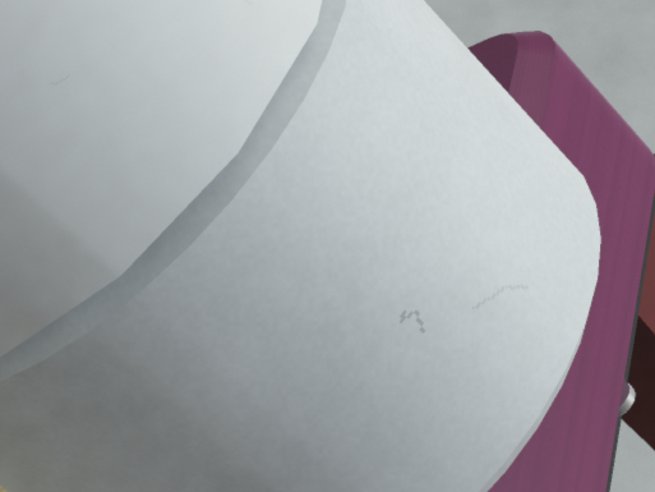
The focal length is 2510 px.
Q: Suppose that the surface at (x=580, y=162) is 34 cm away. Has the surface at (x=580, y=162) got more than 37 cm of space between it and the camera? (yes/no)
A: no
